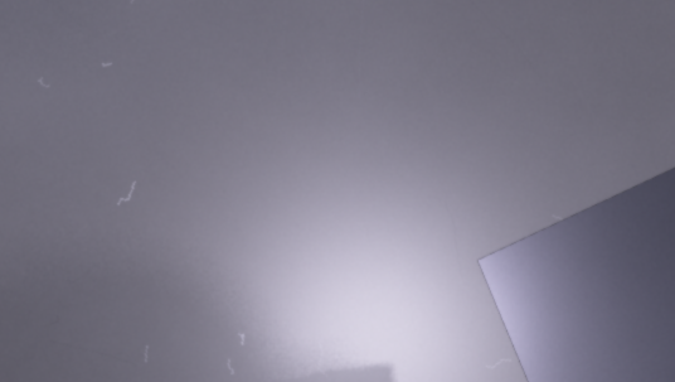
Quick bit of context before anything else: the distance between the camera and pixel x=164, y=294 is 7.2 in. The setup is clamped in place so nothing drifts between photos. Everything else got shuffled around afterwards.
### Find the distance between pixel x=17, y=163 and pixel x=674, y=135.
6.9 in

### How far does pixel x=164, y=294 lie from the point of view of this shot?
7.2 in

